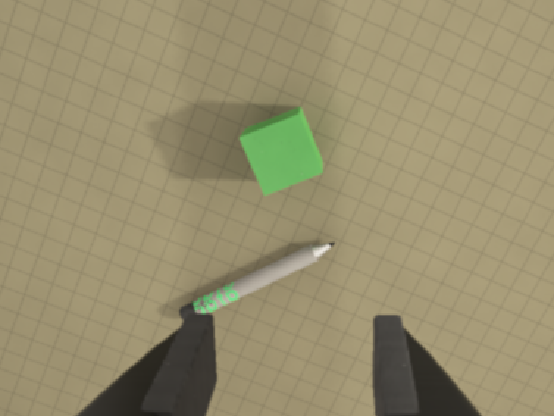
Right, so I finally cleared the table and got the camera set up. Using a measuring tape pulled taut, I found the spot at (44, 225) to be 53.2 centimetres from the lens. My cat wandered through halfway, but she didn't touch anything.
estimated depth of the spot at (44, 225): 53.2 centimetres.
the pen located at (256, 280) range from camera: 51.9 centimetres.
